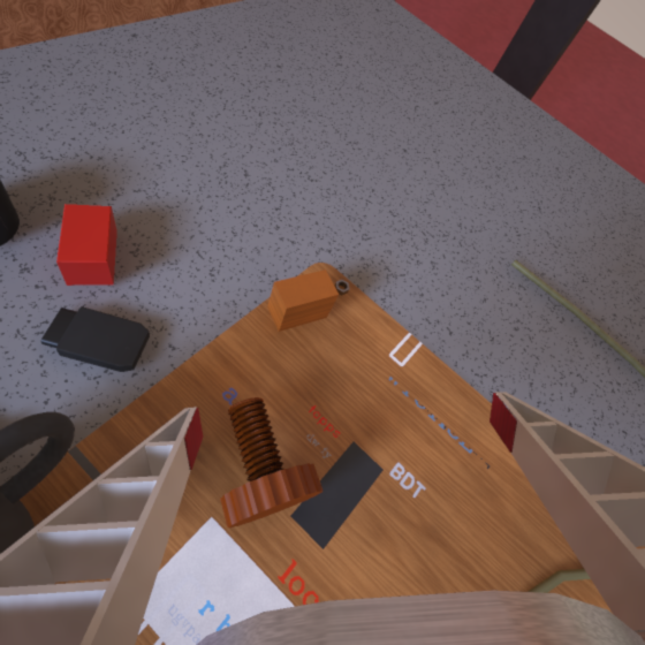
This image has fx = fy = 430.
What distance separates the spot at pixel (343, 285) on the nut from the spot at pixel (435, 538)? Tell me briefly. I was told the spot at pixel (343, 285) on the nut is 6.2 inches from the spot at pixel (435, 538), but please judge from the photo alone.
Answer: Estimated: 6.8 inches.
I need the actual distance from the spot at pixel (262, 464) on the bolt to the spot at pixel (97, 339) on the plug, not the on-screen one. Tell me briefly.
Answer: They're about 4.7 inches apart.
